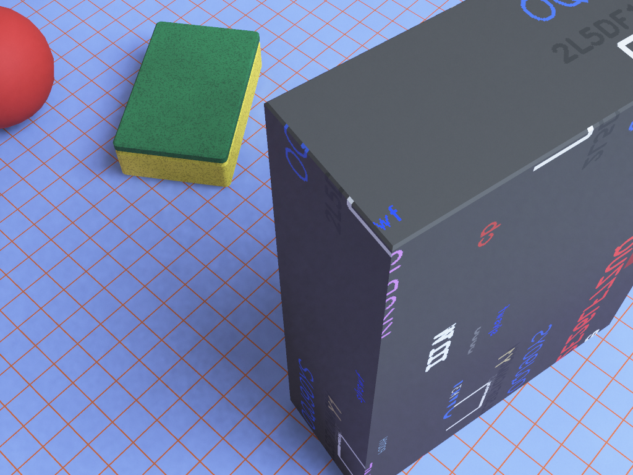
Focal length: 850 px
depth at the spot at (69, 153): 502mm
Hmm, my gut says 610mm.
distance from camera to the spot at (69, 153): 502mm
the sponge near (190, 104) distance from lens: 484mm
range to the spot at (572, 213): 272mm
